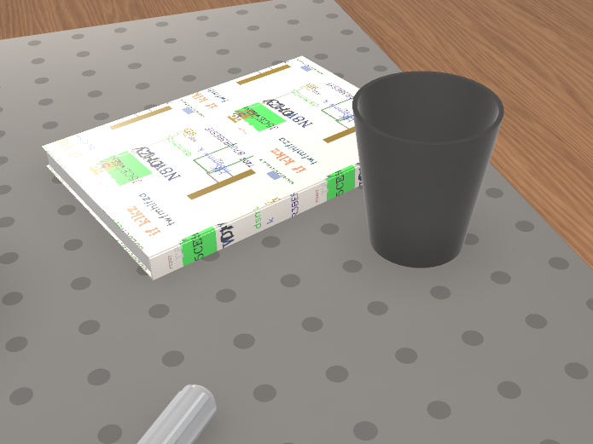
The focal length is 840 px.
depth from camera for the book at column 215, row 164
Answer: roughly 58.5 centimeters
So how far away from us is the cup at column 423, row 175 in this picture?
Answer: roughly 46.6 centimeters
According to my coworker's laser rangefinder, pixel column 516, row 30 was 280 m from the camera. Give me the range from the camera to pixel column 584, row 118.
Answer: roughly 234.5 centimeters
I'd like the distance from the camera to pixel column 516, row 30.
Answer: Roughly 282.2 centimeters. The 280 m figure must have the wrong number or unit.
